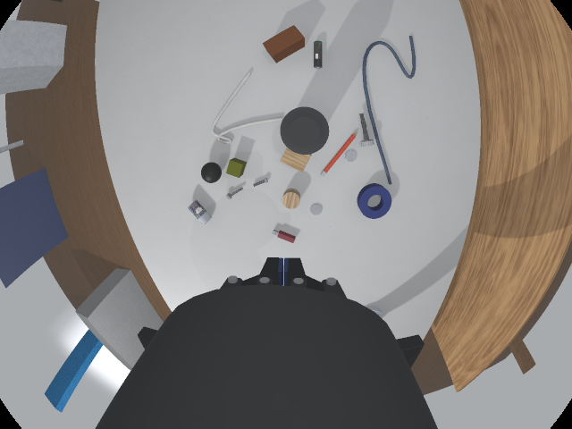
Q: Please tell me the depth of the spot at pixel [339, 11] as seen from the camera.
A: 0.245 m
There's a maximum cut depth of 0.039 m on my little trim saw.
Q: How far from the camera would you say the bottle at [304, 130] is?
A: 0.187 m
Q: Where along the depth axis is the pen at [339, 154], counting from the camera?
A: 0.353 m
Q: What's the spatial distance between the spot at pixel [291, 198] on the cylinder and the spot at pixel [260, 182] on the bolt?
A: 0.066 m
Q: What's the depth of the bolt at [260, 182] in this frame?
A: 0.389 m
